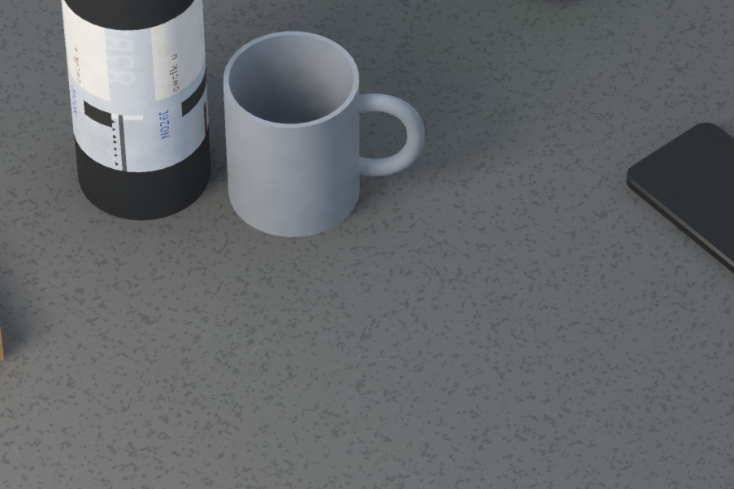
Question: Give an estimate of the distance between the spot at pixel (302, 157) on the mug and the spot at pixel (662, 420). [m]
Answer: 0.24 m

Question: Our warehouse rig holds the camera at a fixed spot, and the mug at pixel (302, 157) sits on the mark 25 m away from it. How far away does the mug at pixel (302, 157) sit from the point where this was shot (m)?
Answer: Roughly 1.89 m. The 25 m figure must have the wrong number or unit.

